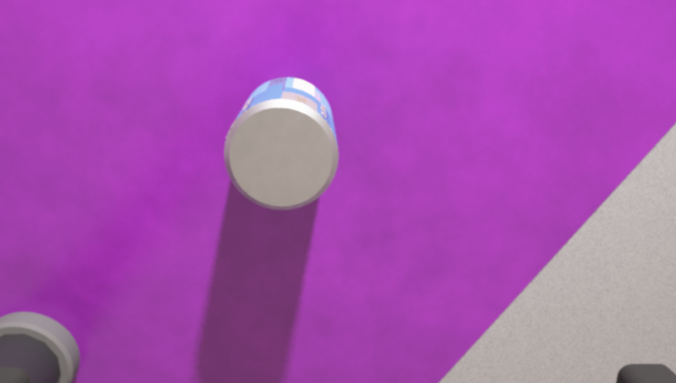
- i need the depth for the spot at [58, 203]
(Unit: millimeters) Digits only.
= 483
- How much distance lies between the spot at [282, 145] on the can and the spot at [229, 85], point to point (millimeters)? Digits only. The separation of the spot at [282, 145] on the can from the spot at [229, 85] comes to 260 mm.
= 260
